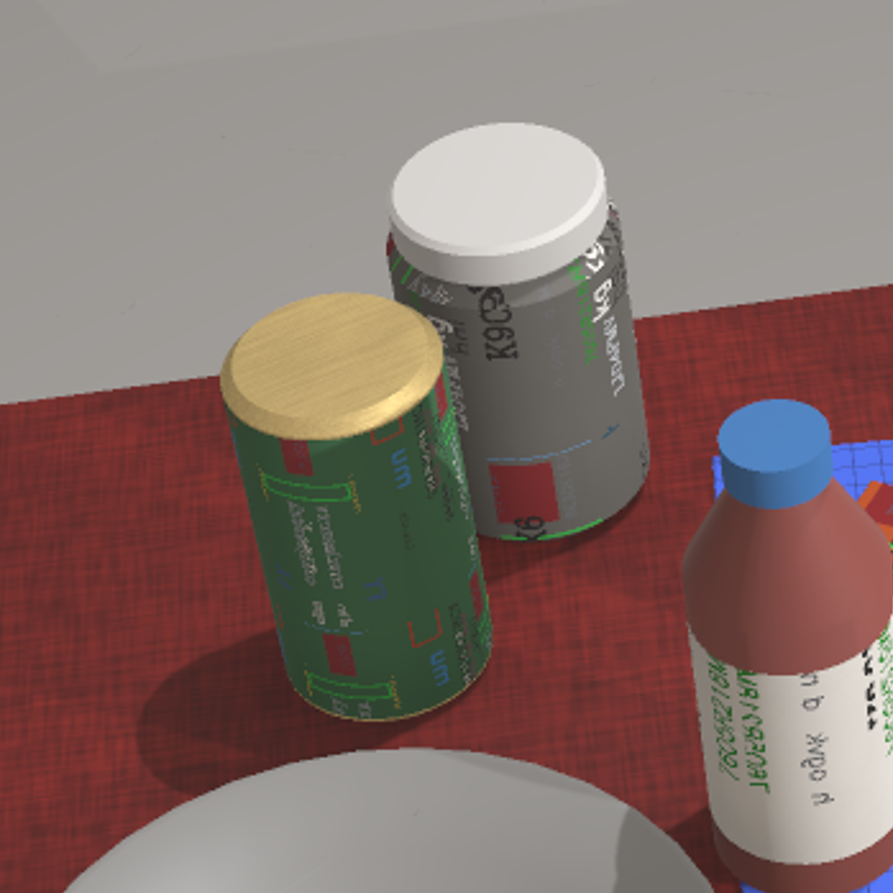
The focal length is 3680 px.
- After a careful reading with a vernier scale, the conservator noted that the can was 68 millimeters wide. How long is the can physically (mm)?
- 140 millimeters end to end.
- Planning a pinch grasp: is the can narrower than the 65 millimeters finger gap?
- No.
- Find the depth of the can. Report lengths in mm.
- That's 1144 millimeters.
